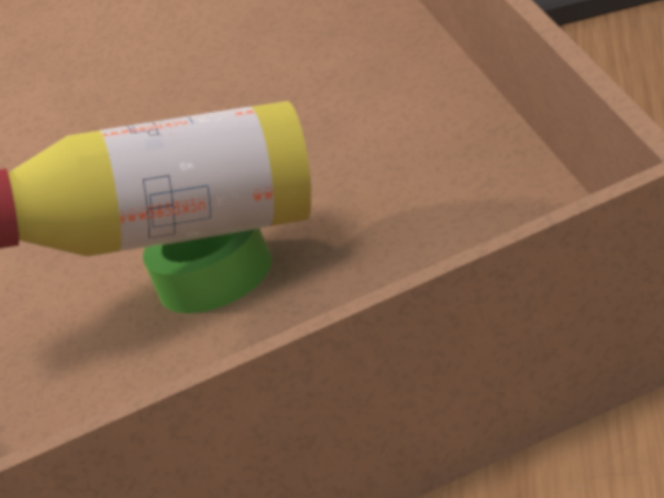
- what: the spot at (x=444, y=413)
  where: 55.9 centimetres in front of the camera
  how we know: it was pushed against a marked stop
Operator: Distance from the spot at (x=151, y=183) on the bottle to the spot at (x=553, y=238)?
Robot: 14 centimetres
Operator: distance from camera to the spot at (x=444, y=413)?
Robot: 55.9 centimetres
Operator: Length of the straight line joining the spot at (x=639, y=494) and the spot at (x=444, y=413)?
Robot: 5.1 centimetres
